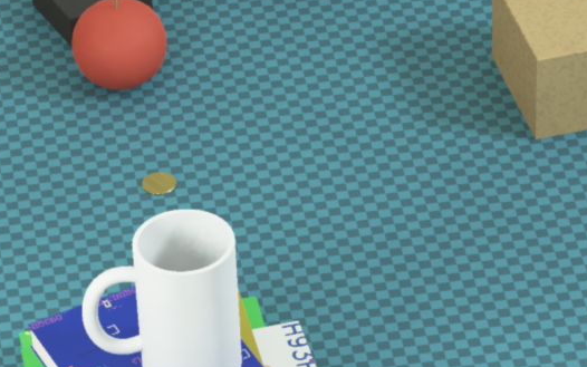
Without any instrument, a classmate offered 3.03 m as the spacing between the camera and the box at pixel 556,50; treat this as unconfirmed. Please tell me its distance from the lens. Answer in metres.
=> around 2.49 m
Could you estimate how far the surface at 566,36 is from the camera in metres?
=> around 2.5 m
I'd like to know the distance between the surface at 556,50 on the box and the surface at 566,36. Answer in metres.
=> around 0.02 m
